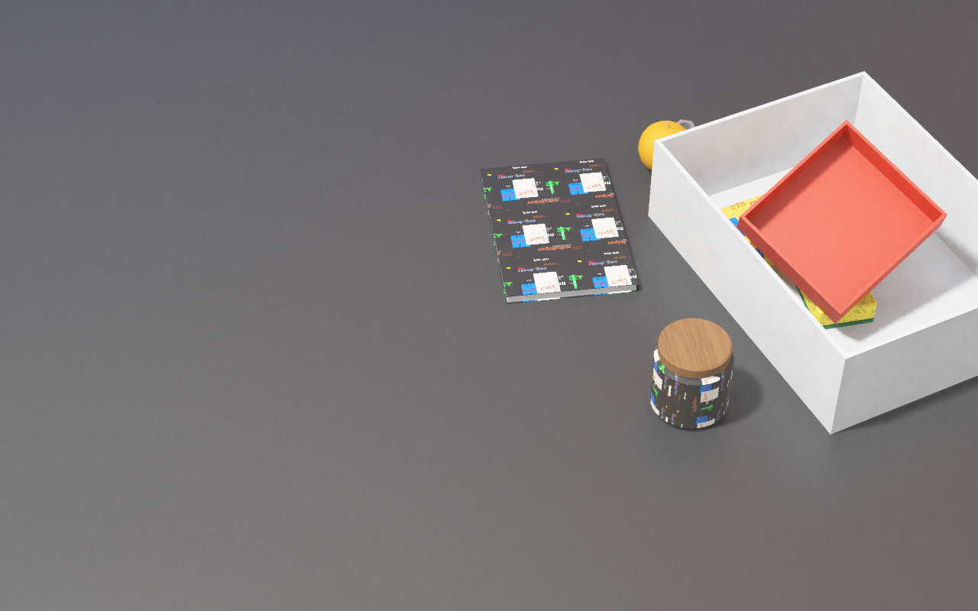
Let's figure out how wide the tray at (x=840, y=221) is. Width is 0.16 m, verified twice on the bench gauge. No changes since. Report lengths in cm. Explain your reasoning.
True size ≈ 16.0 cm (your figure)
So the width is 16.0 cm.
